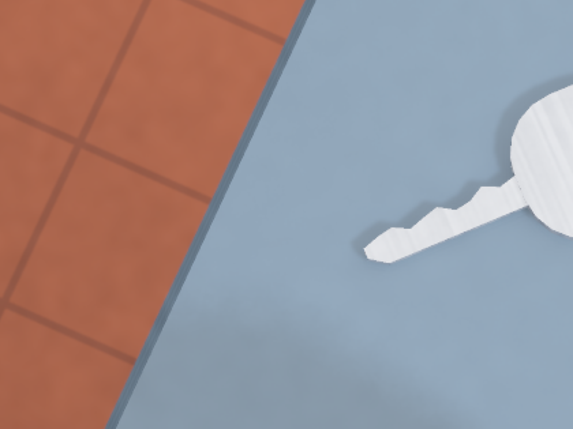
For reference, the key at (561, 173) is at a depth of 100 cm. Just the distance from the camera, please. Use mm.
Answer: 1000 mm
